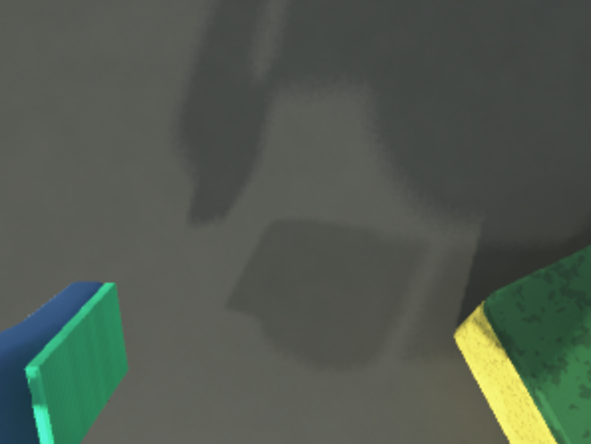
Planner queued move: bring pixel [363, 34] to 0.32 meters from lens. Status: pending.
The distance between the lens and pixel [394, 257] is 0.179 meters.
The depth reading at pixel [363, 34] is 0.212 meters.
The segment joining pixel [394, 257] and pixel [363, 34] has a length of 0.085 meters.
